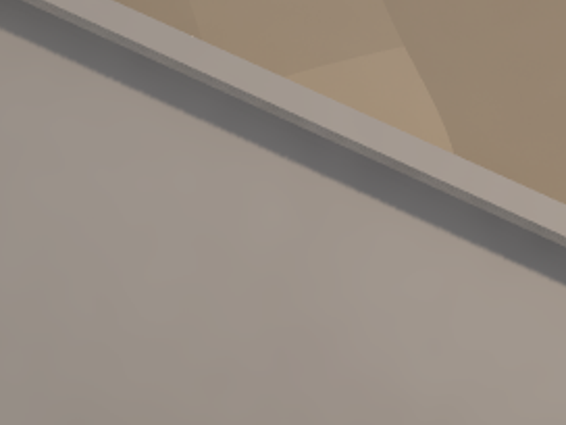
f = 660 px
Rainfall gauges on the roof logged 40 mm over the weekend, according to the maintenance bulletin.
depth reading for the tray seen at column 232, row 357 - 150 mm
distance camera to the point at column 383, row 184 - 150 mm
